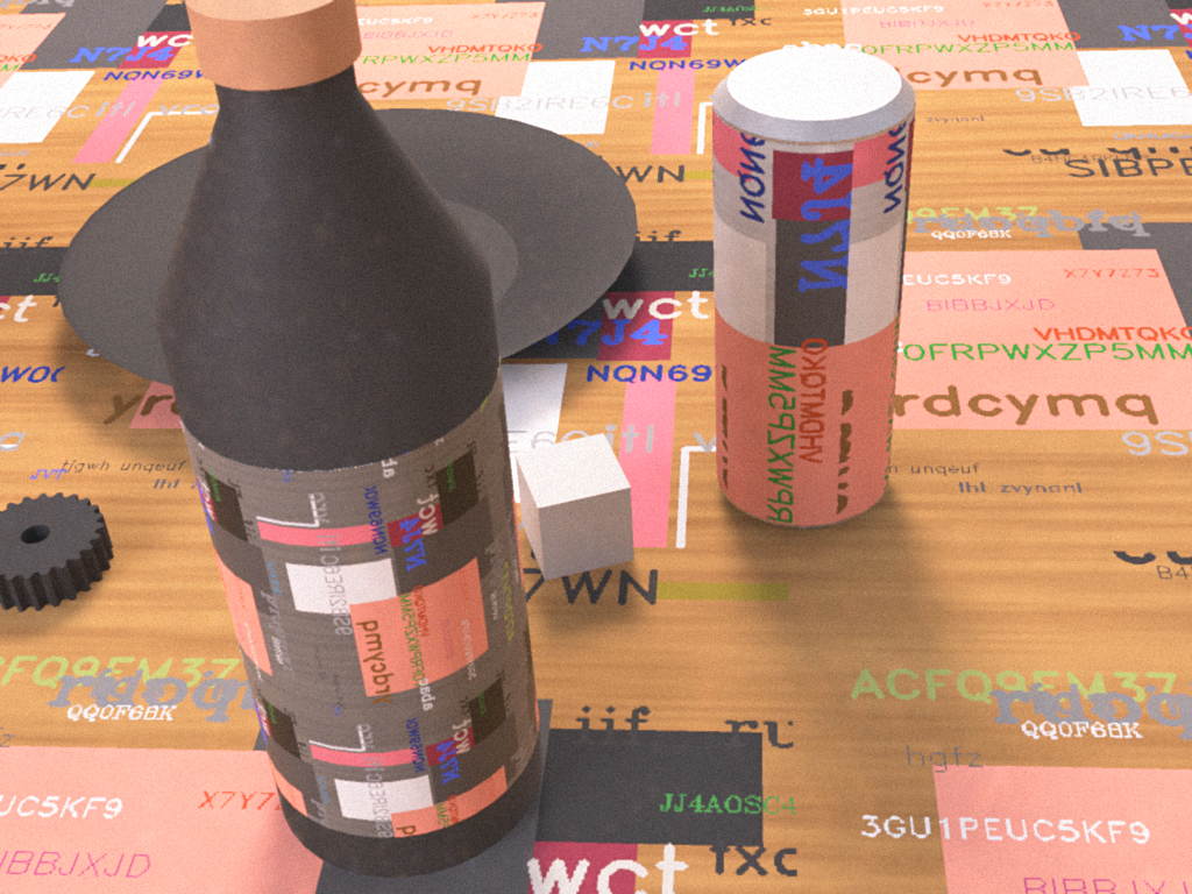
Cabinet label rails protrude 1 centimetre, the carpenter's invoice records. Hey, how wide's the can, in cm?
5.1 centimetres

